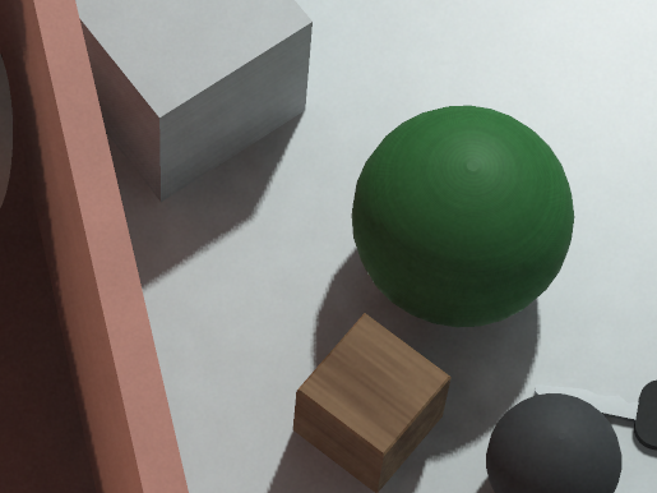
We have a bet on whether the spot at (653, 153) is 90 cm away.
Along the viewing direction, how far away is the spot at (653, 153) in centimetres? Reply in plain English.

That's 89.3 cm.

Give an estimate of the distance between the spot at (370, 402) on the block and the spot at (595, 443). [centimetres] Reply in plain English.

approx 6.6 cm

